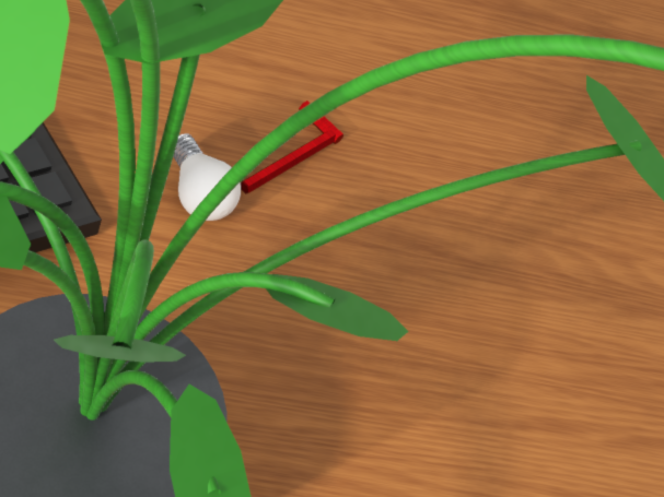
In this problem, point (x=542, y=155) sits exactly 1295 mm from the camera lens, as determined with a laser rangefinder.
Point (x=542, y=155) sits 1295 mm from the camera.
